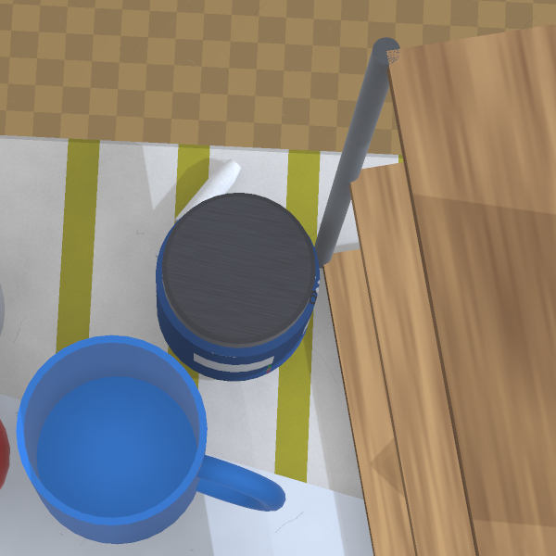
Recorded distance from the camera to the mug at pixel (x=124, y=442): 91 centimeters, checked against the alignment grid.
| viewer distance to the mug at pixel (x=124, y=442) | 91 centimeters. |
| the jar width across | 5.3 centimeters. |
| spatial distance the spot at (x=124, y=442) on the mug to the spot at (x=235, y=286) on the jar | 9.5 centimeters. |
